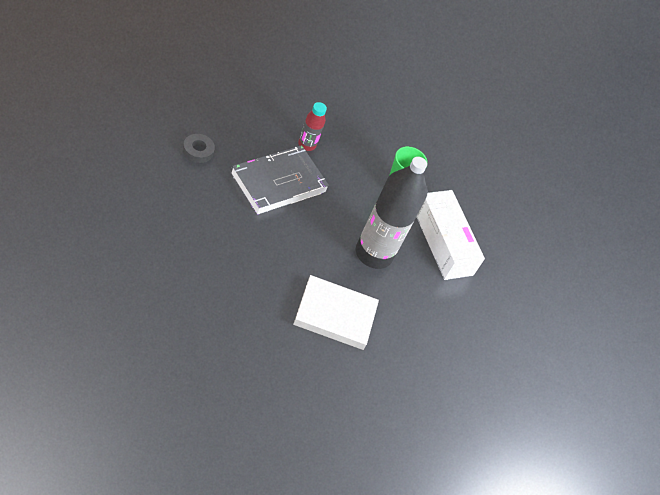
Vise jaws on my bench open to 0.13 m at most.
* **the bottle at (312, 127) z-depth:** 2.18 m
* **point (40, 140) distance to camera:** 2.07 m
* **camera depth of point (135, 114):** 2.18 m
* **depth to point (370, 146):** 2.3 m
